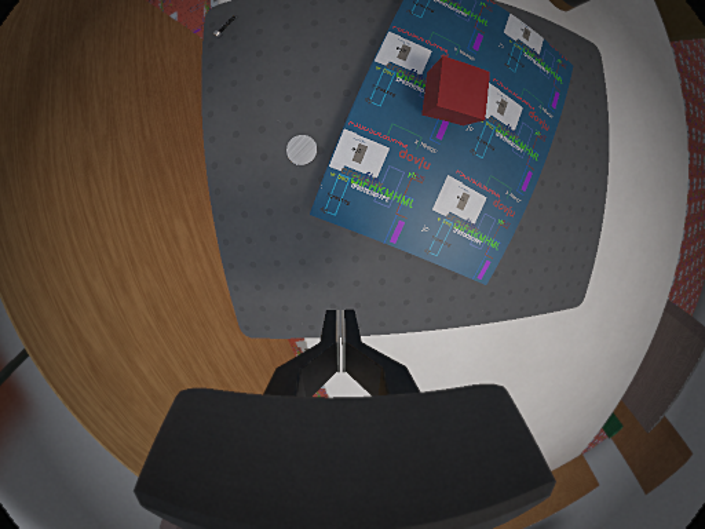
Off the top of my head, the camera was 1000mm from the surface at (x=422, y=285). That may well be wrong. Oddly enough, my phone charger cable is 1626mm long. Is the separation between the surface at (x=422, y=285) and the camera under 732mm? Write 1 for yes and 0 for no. 1
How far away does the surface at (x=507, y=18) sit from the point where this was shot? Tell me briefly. The surface at (x=507, y=18) sits 114mm from the camera.
